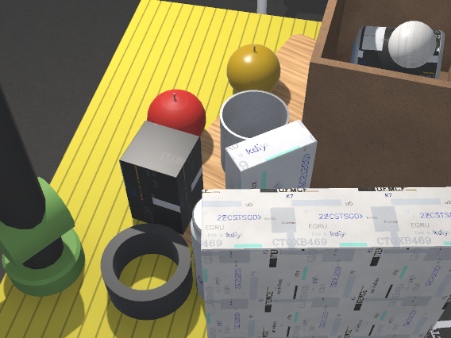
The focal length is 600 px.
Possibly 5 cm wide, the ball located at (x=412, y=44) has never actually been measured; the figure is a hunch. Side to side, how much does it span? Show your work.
Depth ~ 72.6 cm
Opposite edges: (388, 44), (435, 44)
Span in pixels = 435 - 388 = 47 px
True span = depth * span in pixels / focal length = 72.6 * 47 / 600 = 5.7 cm
